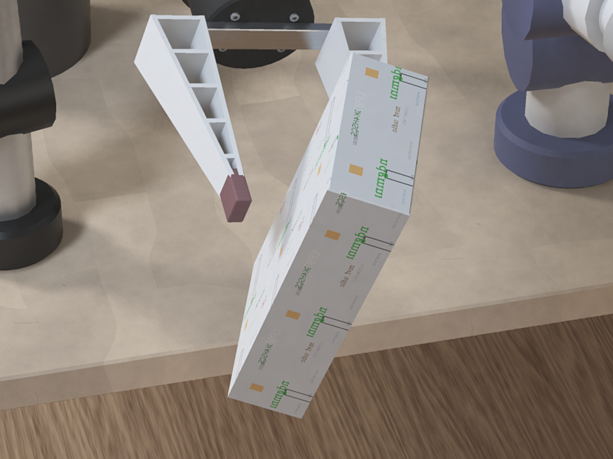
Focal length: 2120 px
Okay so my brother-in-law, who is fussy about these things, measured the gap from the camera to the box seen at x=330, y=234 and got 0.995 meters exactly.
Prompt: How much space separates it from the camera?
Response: 0.995 meters

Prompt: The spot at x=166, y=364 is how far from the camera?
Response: 1.505 meters

